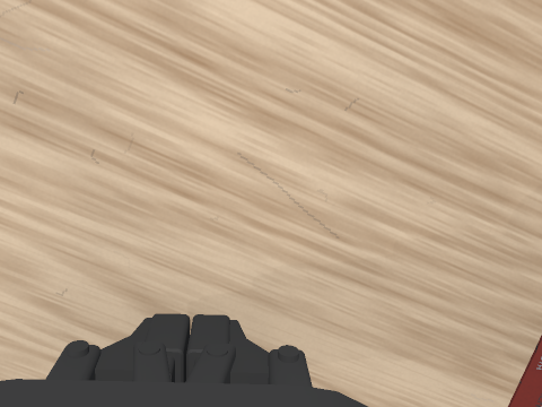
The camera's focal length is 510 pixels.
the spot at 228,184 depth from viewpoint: 0.12 m
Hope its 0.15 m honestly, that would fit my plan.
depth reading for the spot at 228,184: 0.12 m
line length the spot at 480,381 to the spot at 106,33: 0.13 m
